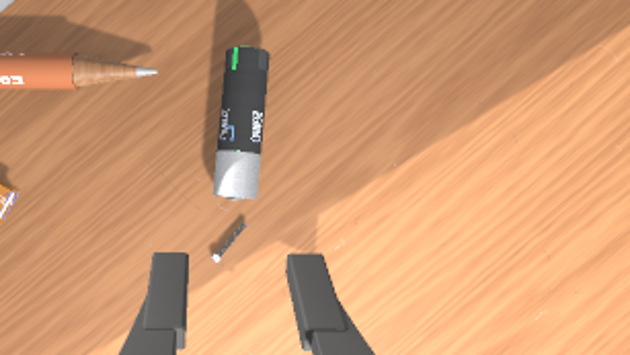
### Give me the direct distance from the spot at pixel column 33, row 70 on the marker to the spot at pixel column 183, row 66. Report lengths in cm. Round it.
~7 cm

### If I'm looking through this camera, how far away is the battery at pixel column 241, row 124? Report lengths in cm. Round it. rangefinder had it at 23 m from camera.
About 23 cm, going by the photo. Is 23 m a typo?

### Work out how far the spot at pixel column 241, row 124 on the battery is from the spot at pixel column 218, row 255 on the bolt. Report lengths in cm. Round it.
~6 cm

